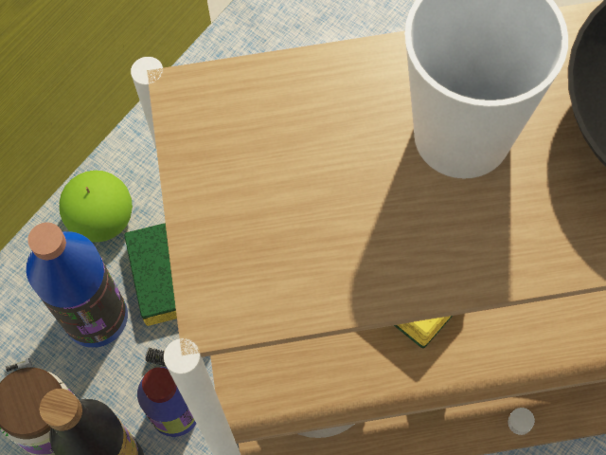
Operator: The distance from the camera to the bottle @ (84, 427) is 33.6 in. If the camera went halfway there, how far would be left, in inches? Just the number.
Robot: 16.8
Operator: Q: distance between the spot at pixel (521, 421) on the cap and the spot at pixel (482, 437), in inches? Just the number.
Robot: 1.6
